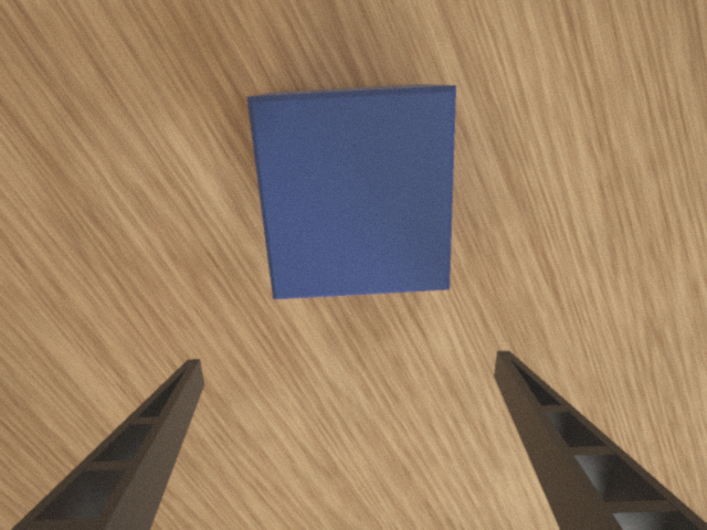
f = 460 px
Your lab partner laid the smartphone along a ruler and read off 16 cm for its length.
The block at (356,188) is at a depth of 9 cm.
